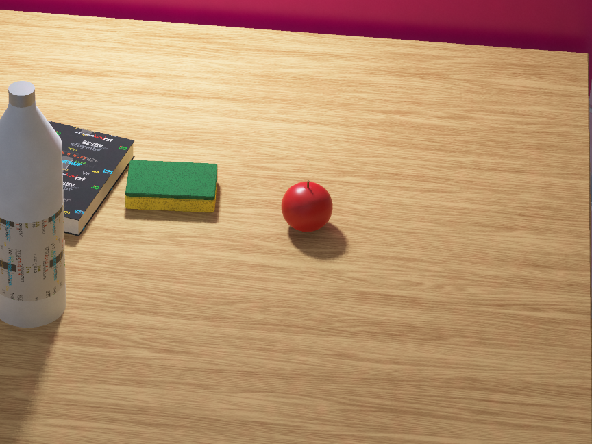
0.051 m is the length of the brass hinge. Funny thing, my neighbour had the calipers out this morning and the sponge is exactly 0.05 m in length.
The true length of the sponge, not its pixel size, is 0.05 m.
